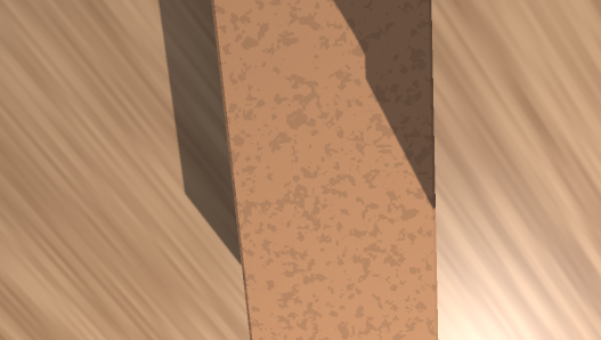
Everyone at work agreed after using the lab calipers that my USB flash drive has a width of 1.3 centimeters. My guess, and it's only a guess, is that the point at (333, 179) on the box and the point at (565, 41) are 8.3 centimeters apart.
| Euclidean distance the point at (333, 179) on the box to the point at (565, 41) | 9.4 centimeters |
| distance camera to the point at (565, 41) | 19.4 centimeters |
